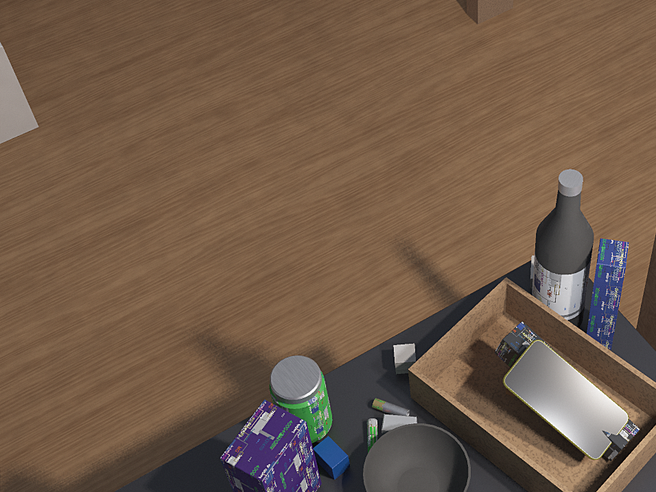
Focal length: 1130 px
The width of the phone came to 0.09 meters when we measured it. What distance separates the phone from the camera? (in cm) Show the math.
Physical size ≈ 9.0 cm, as given
Edge pixels: (547, 422), (584, 377)
Apparent size = sqrt((584 - 547)^2 + (422 - 377)^2) = 58 px
Distance = focal length * physical size / apparent size = 1130 * 9.0 / 58 = 175.3 cm
